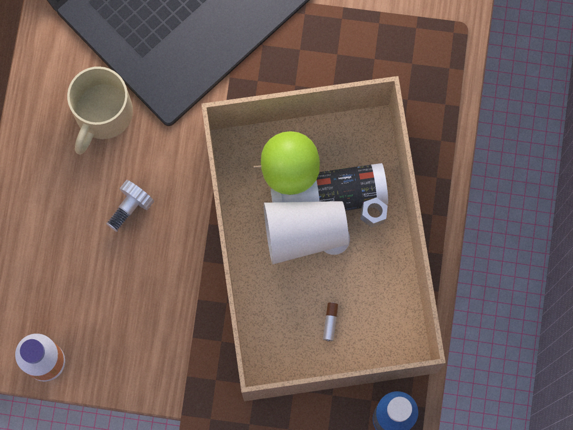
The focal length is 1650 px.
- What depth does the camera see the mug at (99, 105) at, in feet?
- around 7.5 feet
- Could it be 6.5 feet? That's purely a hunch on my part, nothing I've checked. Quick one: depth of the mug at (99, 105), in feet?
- around 7.5 feet
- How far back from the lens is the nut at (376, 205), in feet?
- around 7.2 feet
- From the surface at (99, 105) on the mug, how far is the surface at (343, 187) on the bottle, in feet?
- around 1.2 feet
